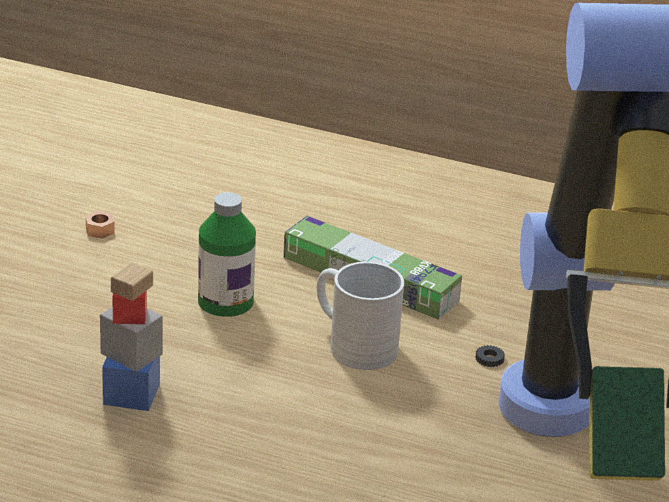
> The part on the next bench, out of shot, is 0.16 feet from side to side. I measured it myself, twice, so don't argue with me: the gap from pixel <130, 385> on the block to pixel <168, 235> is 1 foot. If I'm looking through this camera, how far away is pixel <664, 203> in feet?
5
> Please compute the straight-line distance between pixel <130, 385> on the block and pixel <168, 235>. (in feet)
1
